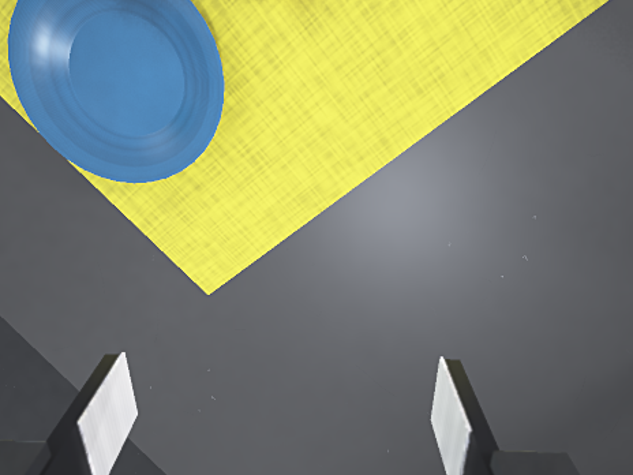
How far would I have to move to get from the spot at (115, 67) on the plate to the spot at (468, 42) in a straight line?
10 inches
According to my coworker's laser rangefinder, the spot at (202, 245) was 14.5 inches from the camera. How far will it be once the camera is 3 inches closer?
11.5 inches
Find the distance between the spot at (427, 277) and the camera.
14.9 inches
